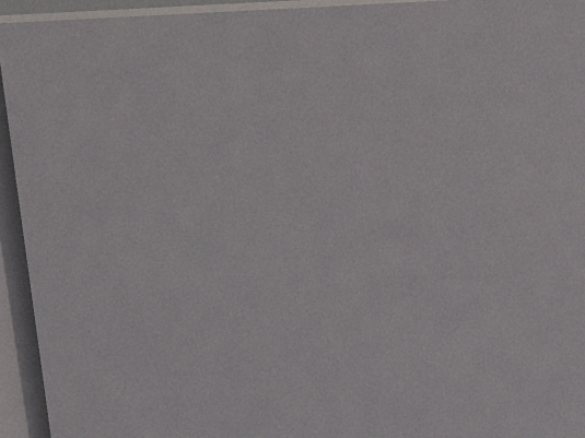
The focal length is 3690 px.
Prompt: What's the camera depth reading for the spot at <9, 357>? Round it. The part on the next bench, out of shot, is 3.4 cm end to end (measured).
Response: Close to 78 cm.

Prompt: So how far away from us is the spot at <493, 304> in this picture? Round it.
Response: Somewhere near 77 cm.

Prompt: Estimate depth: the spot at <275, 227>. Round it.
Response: Close to 74 cm.

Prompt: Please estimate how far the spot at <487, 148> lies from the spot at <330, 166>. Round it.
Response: Estimated: 3 cm.

